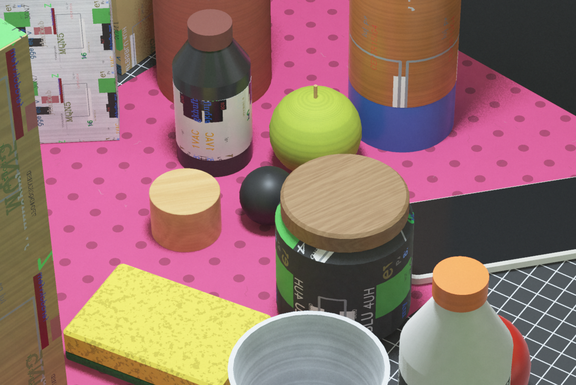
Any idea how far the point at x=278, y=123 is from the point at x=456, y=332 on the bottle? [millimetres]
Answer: roughly 327 mm
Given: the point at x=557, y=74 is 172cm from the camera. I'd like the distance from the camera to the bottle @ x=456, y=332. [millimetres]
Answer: roughly 1077 mm
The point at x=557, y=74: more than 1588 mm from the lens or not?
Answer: yes
